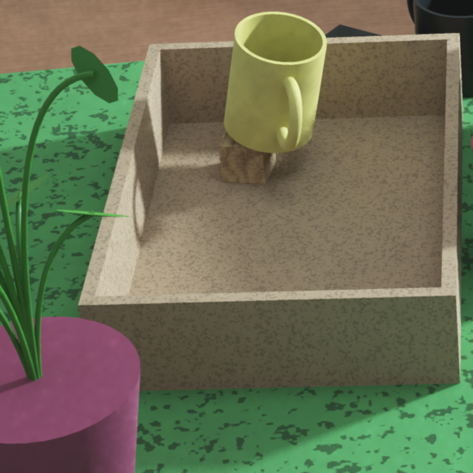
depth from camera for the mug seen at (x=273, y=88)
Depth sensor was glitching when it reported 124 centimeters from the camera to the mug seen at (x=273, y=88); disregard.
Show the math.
Actual size ≈ 11.2 cm
Edge pixels: (266, 151), (284, 12)
Size in pixels = √((284 − 266)² + (151 − 12)²) = 140 px
Focal length ≈ 2100 px
Depth = focal length × actual size ÷ size in pixels = 2100 × 11.2 ÷ 140 = 168.0 cm
